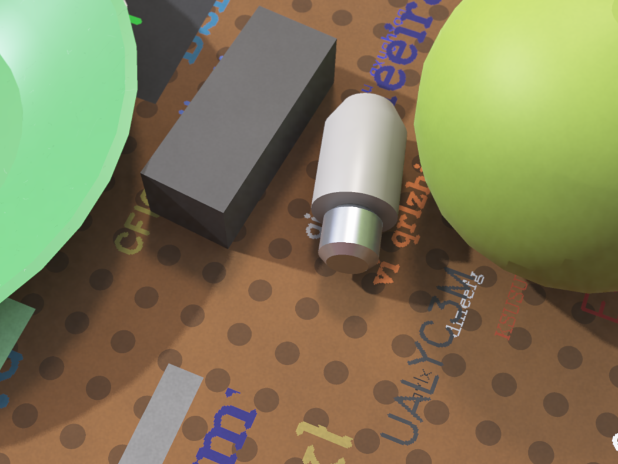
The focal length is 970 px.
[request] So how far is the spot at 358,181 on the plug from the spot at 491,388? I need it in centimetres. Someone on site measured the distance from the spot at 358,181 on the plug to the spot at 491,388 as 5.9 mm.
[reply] I think there's been a mix-up: it looks like 5.9 cm, not 5.9 mm.
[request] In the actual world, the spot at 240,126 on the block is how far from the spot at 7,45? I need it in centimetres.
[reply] approx. 7.7 cm
